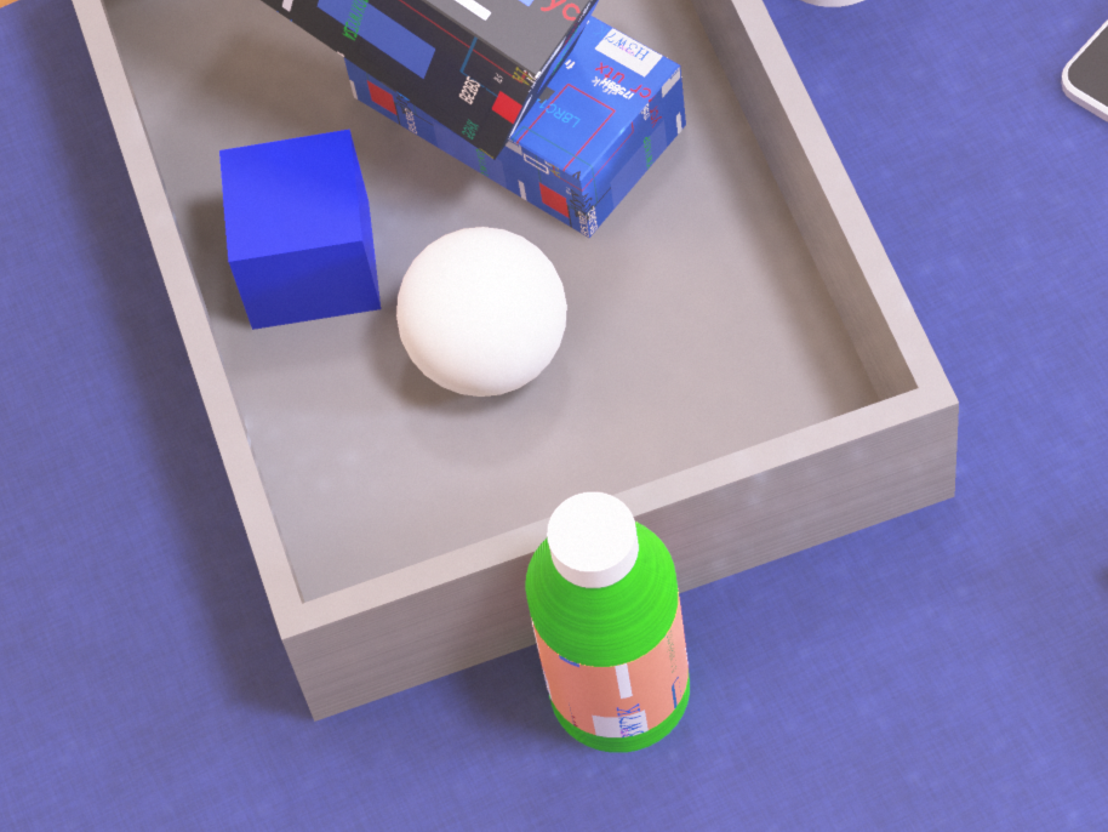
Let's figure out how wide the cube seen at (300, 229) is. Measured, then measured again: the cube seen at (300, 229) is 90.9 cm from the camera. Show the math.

Distance ≈ 90.9 cm, as given
Edge pixels: (226, 241), (370, 218)
Span in pixels = √((370 - 226)² + (241 - 218)²) = 146 px
Focal length ≈ 3030 px
True span = distance · span in pixels / focal length = 90.9 · 146 / 3030 = 4.4 cm
